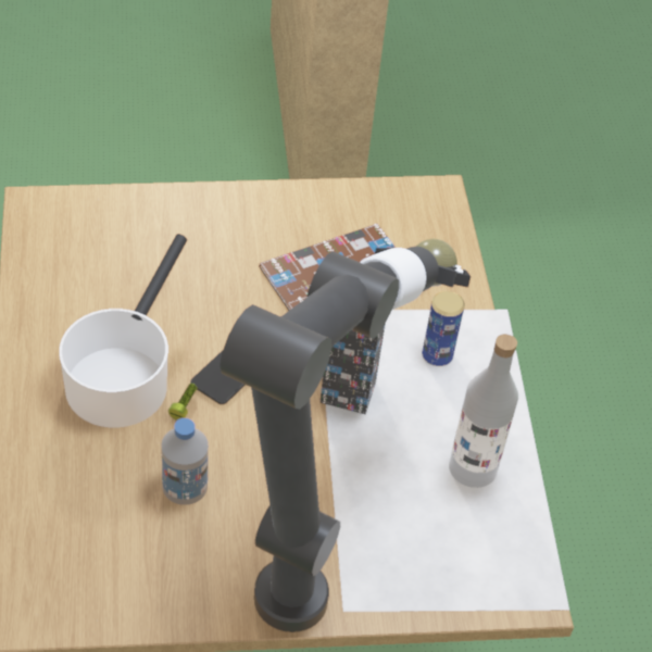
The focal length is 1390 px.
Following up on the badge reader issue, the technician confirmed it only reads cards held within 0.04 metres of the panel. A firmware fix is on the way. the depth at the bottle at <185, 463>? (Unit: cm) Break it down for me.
Physical size ≈ 6.7 cm
Endpoints: (162, 461), (208, 461)
Apparent size = 208 - 162 = 46 px
Distance from the camera = focal length * physical size / apparent size = 1390 * 6.7 / 46 = 202.5 cm
